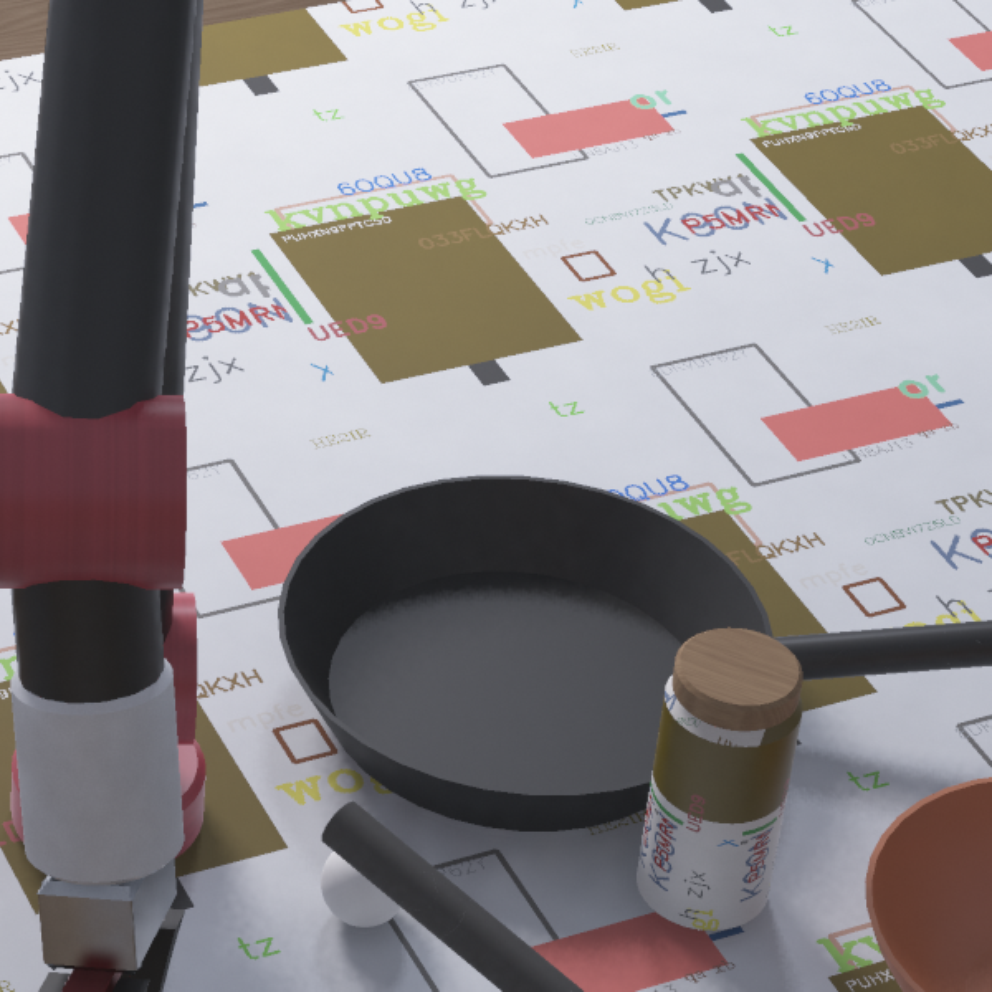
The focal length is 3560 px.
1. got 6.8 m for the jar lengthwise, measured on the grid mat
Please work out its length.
That 6.8 m doesn't fit this picture. I'd estimate 0.14 m.
